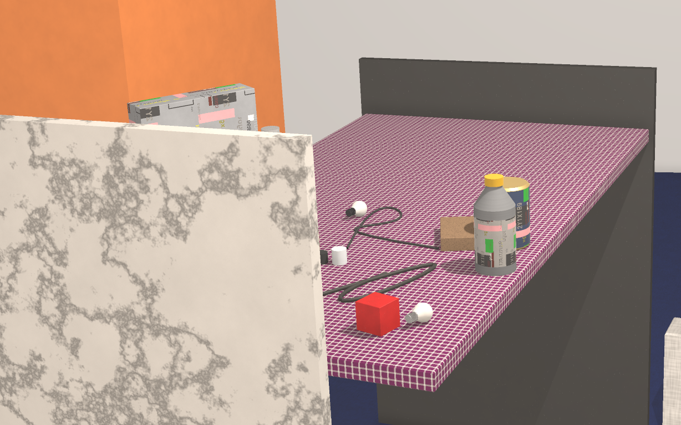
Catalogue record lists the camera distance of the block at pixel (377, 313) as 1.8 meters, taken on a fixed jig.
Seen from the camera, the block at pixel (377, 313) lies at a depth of 1.8 meters.
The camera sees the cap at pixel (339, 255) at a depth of 2.09 meters.
